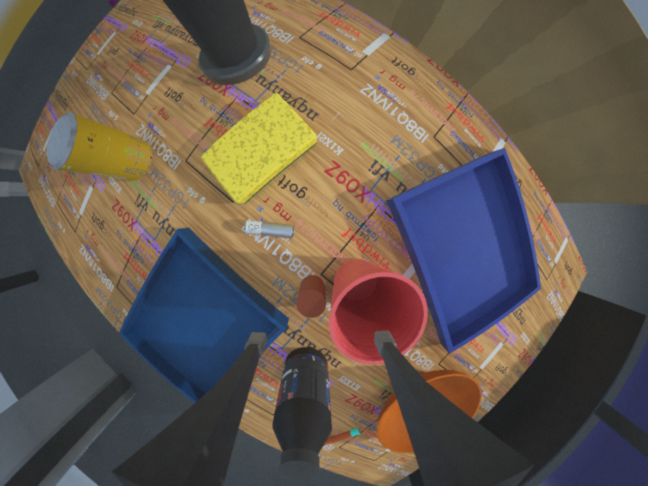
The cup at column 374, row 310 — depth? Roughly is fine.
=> 24 centimeters
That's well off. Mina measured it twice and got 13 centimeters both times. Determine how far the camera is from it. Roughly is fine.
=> 13 centimeters
